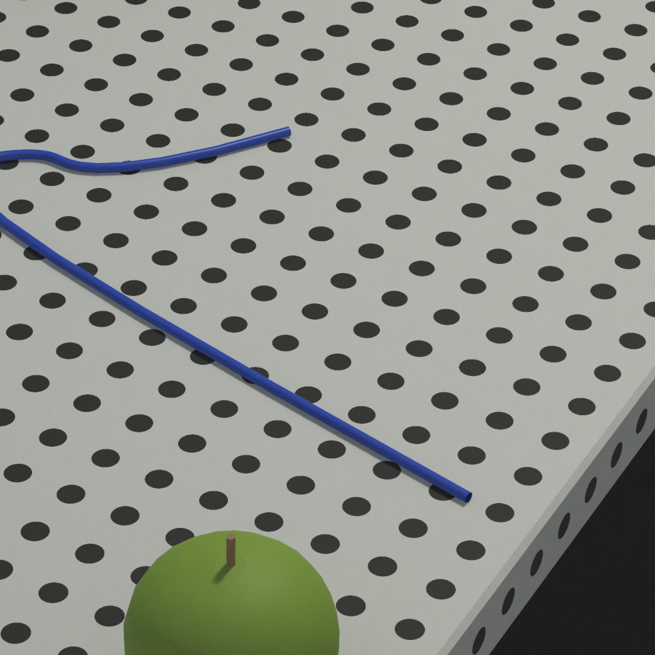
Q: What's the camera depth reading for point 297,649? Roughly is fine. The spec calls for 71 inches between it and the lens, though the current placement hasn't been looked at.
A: around 31 inches
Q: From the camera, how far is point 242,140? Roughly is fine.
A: around 41 inches
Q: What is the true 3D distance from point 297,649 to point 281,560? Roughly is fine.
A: around 1 inch
